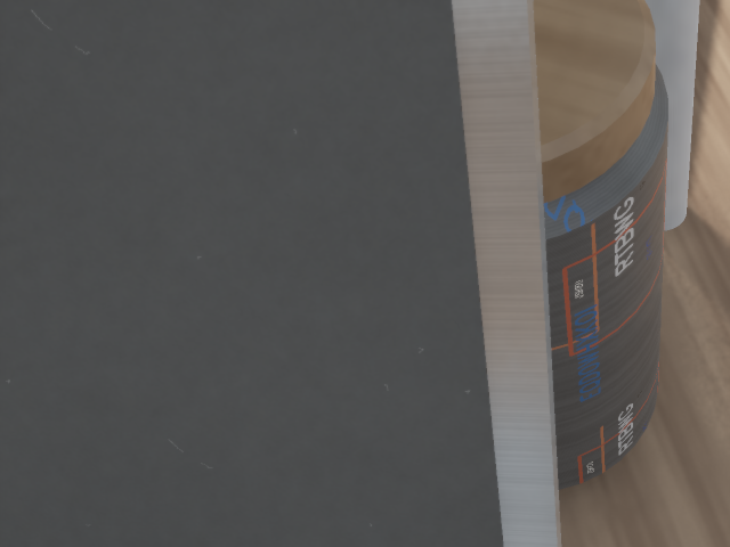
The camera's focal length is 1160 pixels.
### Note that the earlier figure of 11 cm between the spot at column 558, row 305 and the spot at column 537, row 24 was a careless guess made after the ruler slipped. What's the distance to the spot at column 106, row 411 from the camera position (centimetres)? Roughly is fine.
19 cm

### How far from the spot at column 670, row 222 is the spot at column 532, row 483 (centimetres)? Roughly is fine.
17 cm

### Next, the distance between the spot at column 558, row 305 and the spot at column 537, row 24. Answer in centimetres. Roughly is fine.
5 cm

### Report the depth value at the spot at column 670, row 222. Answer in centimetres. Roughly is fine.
34 cm

